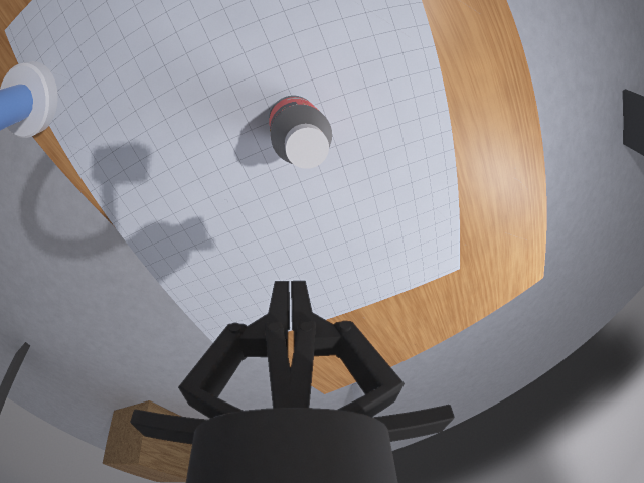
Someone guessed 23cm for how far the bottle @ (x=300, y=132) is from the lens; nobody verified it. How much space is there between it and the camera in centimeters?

18.9

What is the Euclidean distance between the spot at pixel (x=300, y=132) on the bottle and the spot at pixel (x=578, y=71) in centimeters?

159.7

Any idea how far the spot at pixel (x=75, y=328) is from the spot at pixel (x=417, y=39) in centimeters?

193.1

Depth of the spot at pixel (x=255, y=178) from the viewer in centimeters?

31.5

